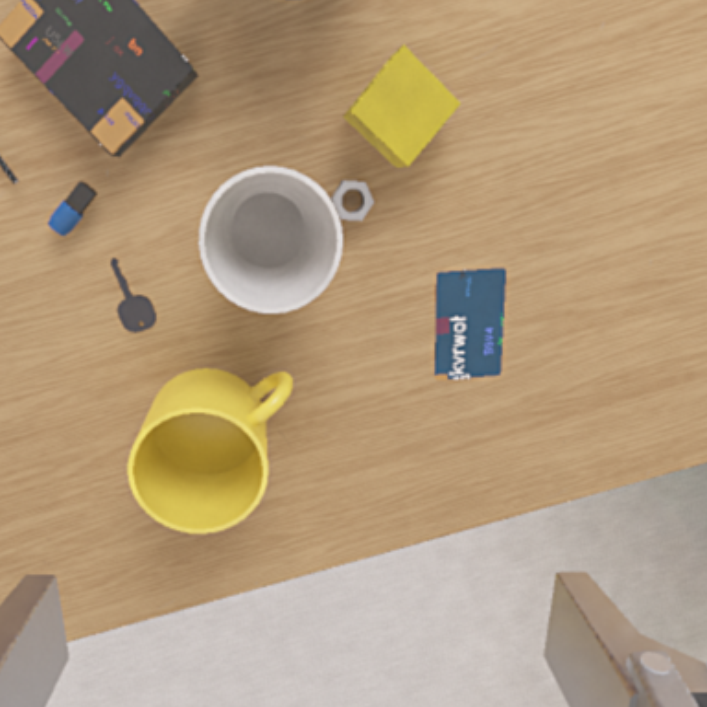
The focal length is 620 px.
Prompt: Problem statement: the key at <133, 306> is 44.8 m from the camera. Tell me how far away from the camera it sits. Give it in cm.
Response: That 44.8 m doesn't fit this picture. I'd estimate 44.8cm.

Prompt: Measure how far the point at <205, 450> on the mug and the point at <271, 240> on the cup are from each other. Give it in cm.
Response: 17.3cm.

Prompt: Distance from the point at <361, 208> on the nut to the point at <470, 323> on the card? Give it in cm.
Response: 12.5cm.

